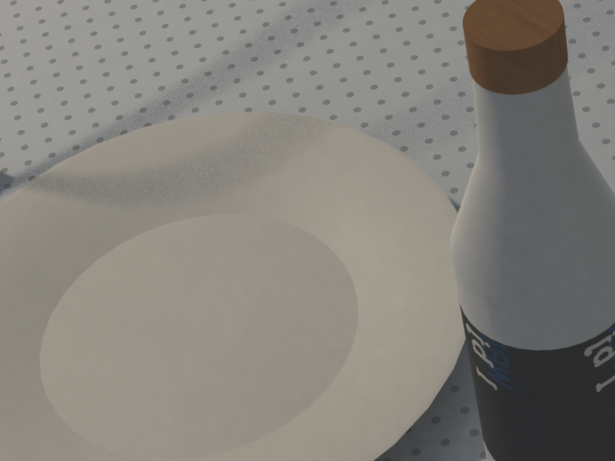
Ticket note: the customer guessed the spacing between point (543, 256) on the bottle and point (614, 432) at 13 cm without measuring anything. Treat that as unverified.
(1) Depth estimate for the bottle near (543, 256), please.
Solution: 56.3 cm
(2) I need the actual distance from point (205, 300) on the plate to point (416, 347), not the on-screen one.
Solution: 10.7 cm
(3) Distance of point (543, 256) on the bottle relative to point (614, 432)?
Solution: 9.4 cm
